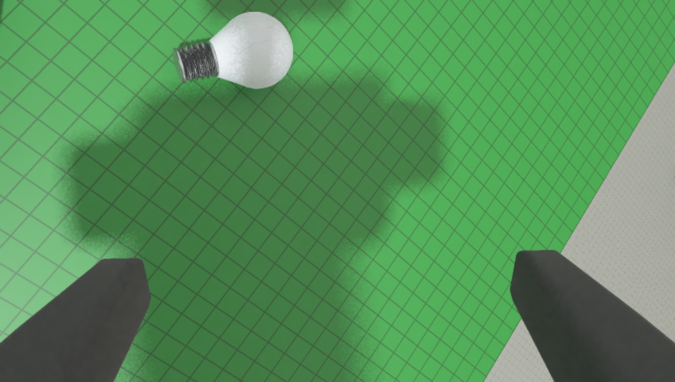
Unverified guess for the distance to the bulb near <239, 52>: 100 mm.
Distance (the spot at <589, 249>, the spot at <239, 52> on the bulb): 1438 mm
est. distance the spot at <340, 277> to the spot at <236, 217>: 50 mm
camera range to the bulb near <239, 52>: 161 mm
